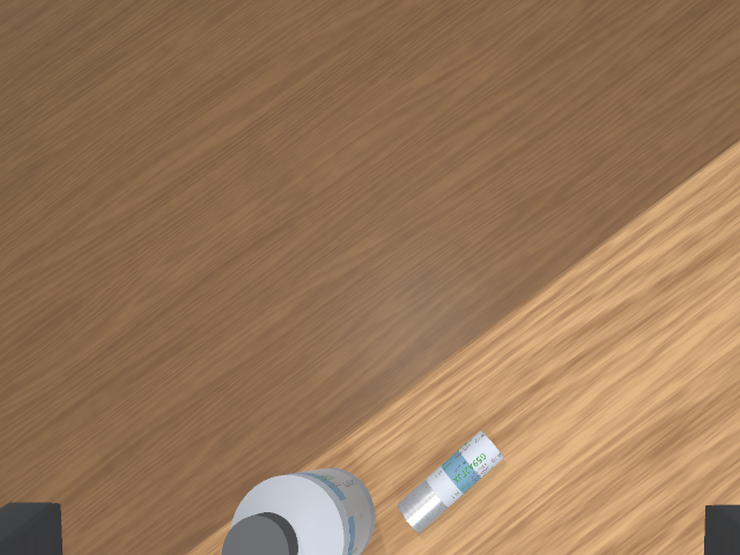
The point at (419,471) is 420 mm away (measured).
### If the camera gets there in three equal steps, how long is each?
It works out to 140 mm.

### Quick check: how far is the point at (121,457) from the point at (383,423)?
It comes to 1045 mm.

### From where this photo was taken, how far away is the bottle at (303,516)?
300 mm from the camera.

